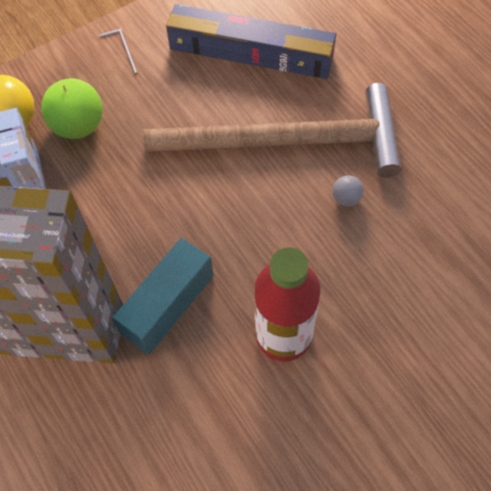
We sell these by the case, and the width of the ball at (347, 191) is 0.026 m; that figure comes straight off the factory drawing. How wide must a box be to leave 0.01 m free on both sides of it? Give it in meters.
Going by the figure you gave, it's 0.046 m.

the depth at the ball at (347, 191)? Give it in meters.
The depth is 0.599 m.

